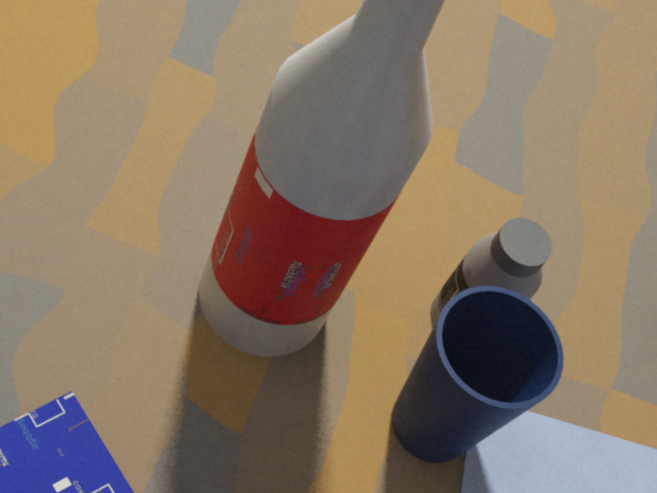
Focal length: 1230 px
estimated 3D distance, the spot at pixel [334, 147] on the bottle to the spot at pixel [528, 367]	0.185m
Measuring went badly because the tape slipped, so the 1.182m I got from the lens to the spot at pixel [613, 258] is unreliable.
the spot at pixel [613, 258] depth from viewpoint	0.797m
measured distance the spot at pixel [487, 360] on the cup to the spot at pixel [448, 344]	0.023m
